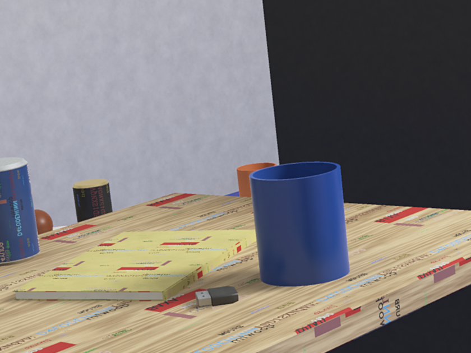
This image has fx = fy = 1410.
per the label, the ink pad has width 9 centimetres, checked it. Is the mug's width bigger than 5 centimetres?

Yes

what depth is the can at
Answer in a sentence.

It's 153 centimetres away.

